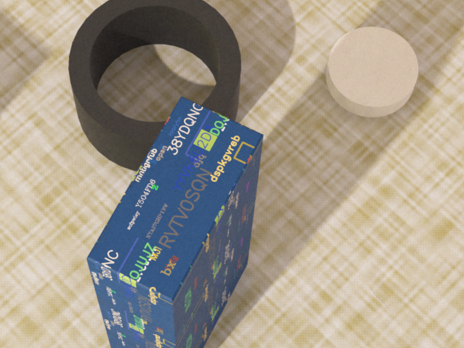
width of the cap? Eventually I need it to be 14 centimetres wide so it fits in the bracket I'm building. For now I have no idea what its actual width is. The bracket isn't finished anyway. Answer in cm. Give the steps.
Depth: about 73.0 cm
Endpoints: (328, 59), (414, 84)
Apparent span = sqrt((414 - 328)^2 + (84 - 59)^2) = 90 px
Focal length: about 1200 px
Real span = depth * apparent span / focal length = 73.0 * 90 / 1200 = 5.5 cm
